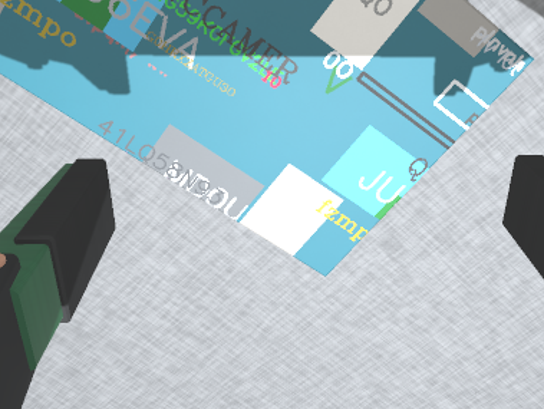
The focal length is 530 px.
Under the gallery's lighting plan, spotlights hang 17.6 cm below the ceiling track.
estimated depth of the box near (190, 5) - 17.3 cm.
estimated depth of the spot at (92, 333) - 34.9 cm.
